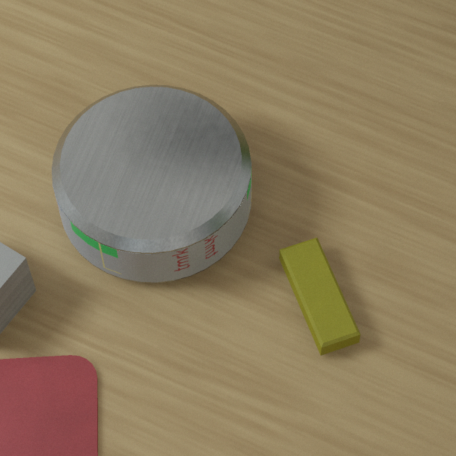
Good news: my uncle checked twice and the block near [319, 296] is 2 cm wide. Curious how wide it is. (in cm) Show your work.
Actual span ≈ 2.0 cm, as given
So the width is 2.0 cm.
